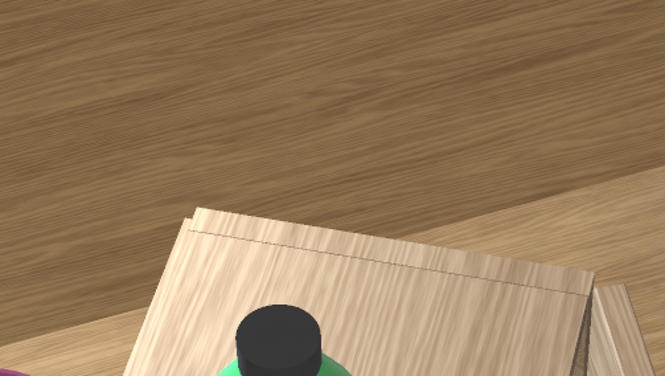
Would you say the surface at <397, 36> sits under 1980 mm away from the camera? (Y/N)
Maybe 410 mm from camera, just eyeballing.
N
